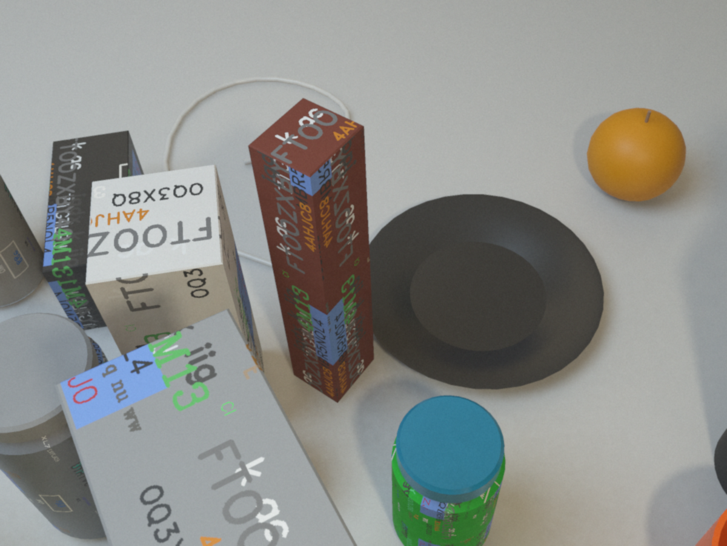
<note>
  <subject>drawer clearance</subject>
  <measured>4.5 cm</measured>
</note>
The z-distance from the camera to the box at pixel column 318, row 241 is 40.9 cm.
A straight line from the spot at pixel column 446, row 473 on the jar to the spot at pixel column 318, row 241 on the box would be 13.4 cm long.
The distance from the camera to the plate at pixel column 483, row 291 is 59.3 cm.
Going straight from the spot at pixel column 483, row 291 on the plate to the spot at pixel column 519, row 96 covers 23.4 cm.
